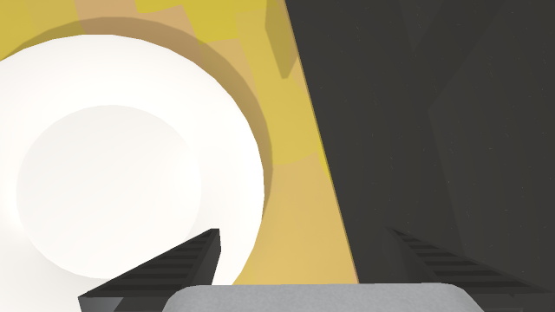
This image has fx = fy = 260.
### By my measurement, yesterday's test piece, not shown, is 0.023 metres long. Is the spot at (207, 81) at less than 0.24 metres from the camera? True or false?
True

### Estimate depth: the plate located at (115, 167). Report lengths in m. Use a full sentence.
The distance between the lens and the plate located at (115, 167) is 0.2 metres.

